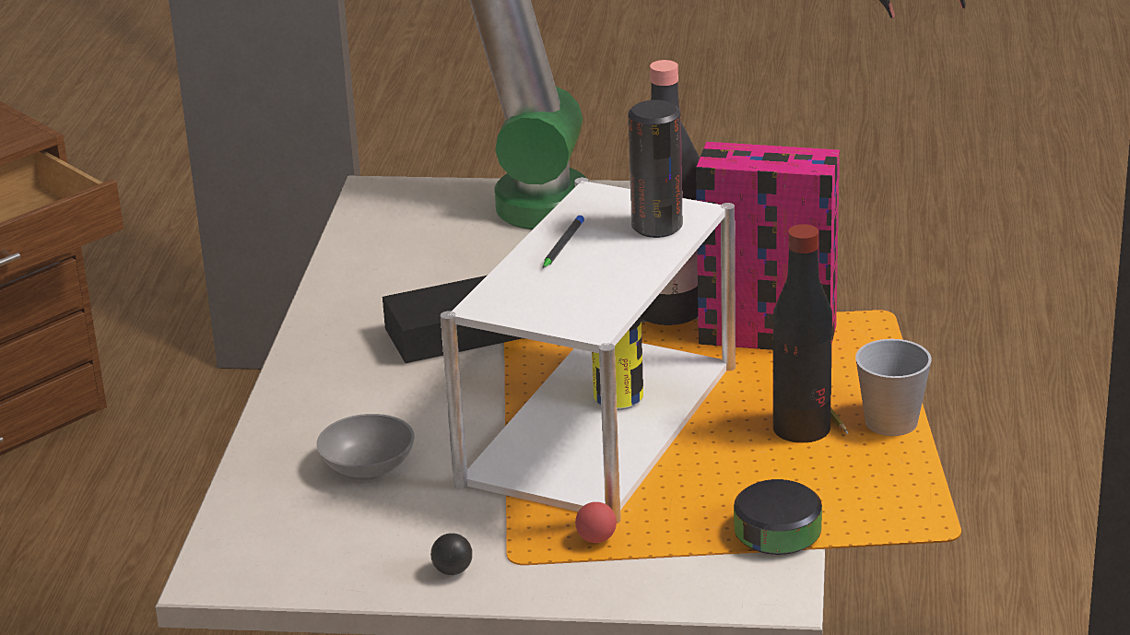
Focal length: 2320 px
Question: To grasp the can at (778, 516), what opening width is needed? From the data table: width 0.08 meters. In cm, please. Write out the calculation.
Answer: True size ~ 8.0 cm (given)
Answer: 8.0 cm
